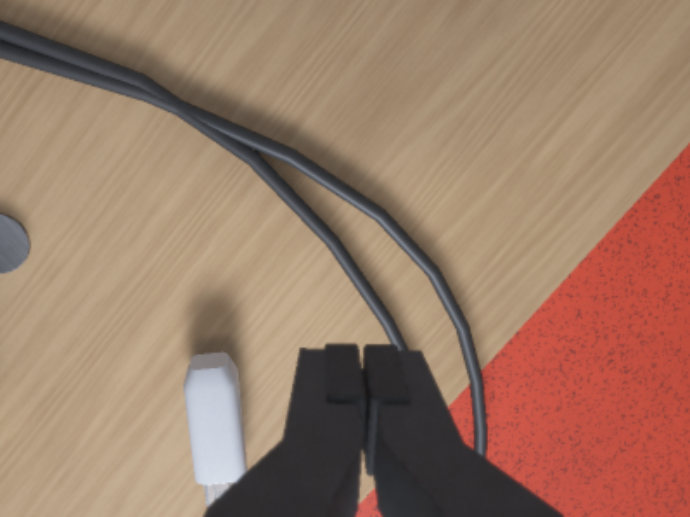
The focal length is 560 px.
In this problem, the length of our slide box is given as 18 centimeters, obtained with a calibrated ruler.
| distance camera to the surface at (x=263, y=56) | 15.7 centimeters |
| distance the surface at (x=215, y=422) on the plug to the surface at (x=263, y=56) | 11.1 centimeters |
